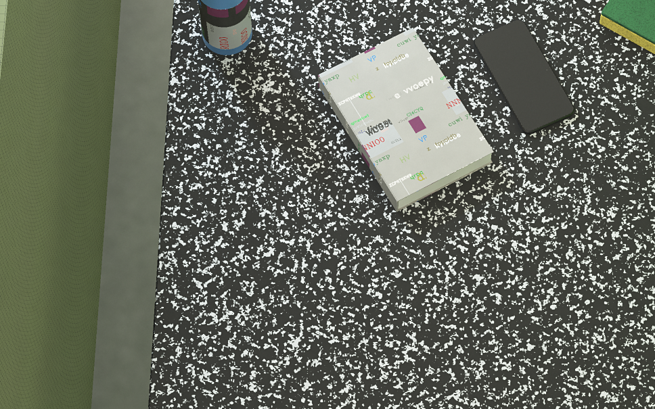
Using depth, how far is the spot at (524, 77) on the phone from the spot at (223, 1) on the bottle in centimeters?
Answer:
38 cm
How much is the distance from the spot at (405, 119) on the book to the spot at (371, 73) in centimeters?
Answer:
7 cm
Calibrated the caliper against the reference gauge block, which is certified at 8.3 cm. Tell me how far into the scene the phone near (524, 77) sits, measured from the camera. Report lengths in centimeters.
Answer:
297 cm
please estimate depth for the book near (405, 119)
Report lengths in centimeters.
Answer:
292 cm
